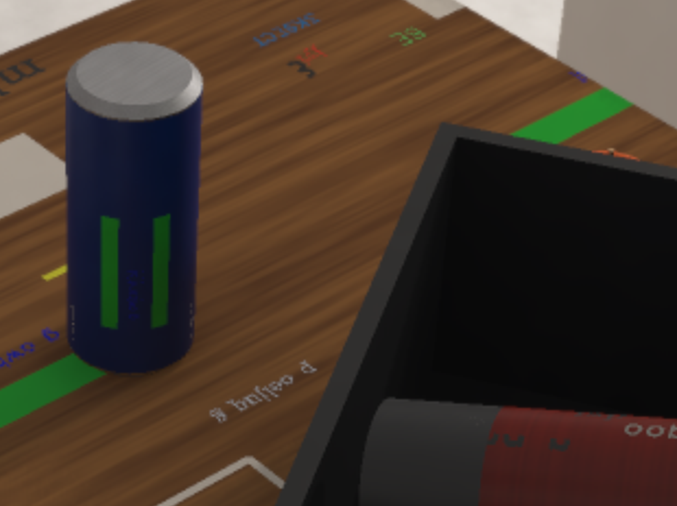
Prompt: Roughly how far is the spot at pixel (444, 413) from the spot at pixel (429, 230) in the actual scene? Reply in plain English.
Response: Roughly 14.2 cm in a straight line.

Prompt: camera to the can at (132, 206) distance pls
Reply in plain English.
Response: Approximately 100.7 cm.

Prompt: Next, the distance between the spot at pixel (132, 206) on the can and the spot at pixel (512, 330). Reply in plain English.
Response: Roughly 16.4 cm in a straight line.

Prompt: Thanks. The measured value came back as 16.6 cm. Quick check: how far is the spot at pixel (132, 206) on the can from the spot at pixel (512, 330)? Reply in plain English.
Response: I'll go with the given 16.6 cm.

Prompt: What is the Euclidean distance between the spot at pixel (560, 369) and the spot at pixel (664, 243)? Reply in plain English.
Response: 8 cm

